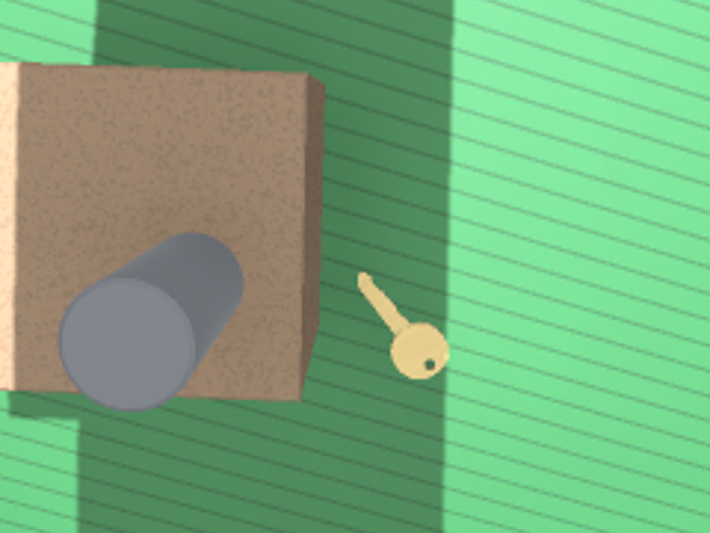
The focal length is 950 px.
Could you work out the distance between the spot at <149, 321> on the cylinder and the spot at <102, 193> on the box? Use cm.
About 7.3 cm
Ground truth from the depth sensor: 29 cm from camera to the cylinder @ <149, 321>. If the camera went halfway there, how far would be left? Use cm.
14.5 cm
